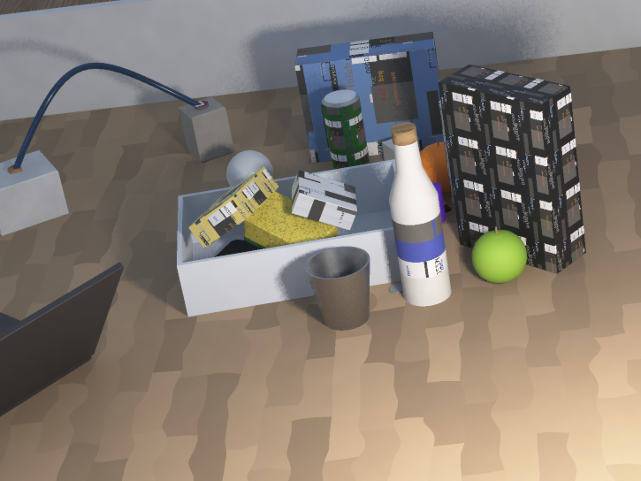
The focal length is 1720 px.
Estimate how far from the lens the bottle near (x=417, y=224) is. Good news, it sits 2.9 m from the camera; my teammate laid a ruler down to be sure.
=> 2.9 m, as you mentioned.
